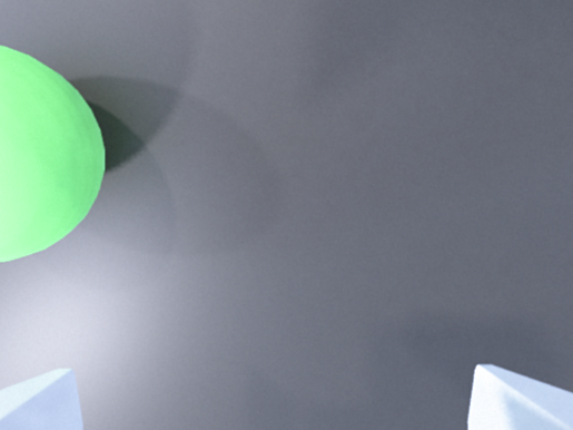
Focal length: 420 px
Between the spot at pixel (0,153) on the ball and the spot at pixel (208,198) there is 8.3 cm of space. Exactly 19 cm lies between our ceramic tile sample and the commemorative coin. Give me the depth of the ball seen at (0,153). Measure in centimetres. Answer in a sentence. The depth is 10.9 cm.
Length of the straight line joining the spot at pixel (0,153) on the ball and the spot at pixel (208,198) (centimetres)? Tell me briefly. 8.3 cm, as you mentioned.
